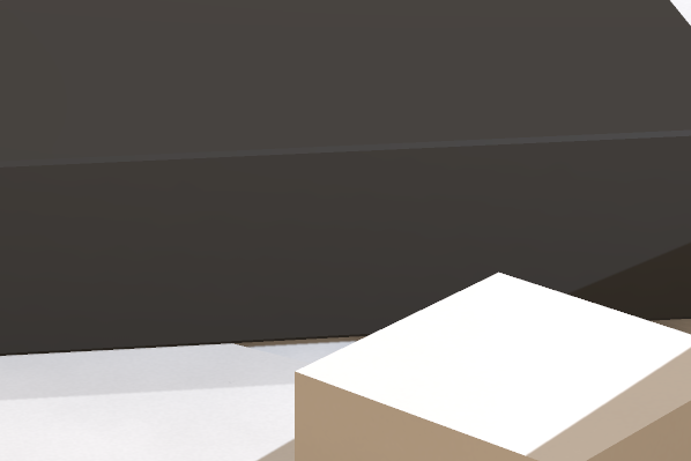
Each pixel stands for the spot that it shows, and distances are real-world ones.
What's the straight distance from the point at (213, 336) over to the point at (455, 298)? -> 4 inches
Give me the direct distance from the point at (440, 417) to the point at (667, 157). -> 5.6 inches
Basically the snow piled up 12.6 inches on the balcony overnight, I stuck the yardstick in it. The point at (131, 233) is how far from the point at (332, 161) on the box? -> 1.4 inches
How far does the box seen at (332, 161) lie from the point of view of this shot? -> 20.4 inches
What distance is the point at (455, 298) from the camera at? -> 17.1 inches
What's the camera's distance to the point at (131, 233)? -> 20.4 inches
